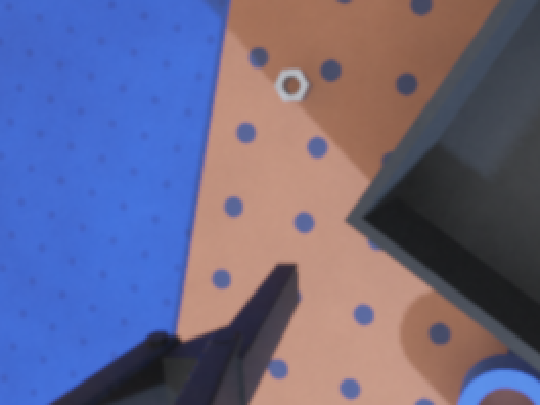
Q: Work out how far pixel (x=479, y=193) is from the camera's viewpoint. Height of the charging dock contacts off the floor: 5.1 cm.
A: Estimated at 24.8 cm.
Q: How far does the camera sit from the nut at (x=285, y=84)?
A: I'd estimate 28.4 cm.
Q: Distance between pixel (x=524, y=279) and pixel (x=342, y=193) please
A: The distance is about 10.5 cm.
